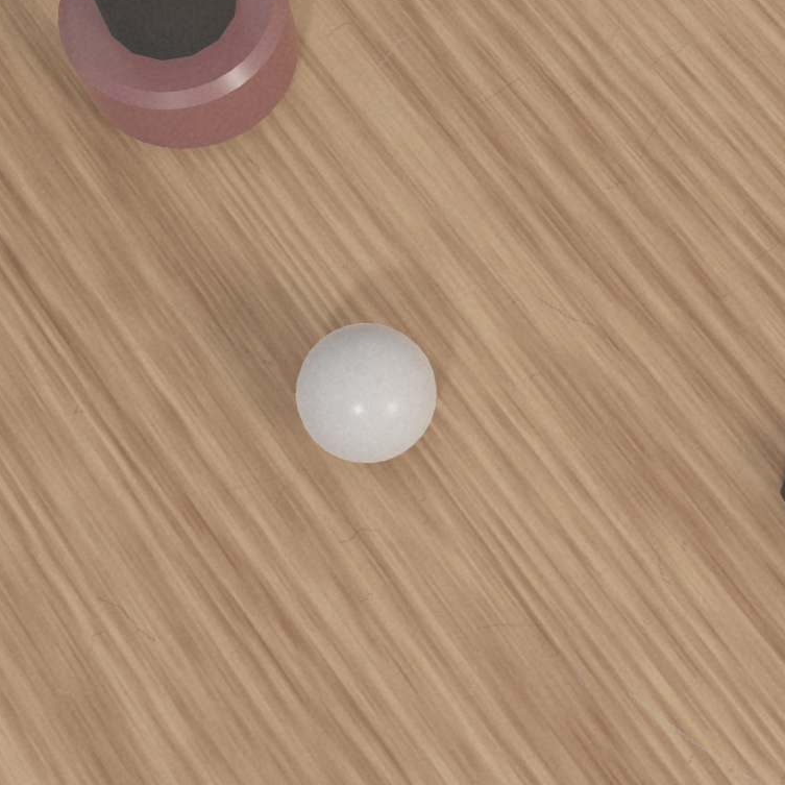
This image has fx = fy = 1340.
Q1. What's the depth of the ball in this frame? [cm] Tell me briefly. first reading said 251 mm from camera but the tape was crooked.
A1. I'd estimate 39.1 cm.

